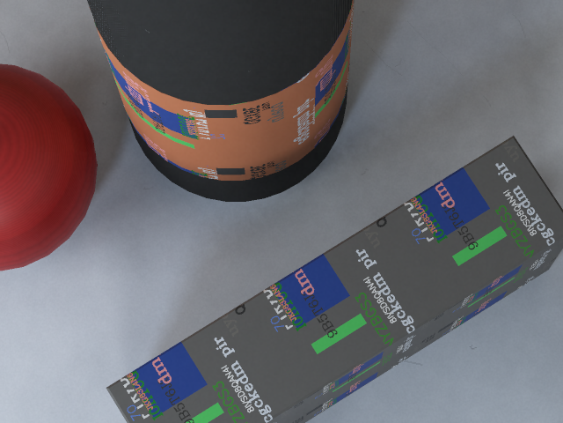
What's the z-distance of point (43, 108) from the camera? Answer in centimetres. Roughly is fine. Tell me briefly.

The camera sees point (43, 108) at a depth of 77cm.

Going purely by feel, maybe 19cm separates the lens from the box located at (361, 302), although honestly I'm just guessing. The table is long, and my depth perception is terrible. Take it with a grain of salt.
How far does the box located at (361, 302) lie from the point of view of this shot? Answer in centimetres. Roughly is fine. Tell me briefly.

Along the camera's viewing axis, the box located at (361, 302) is 73cm out.

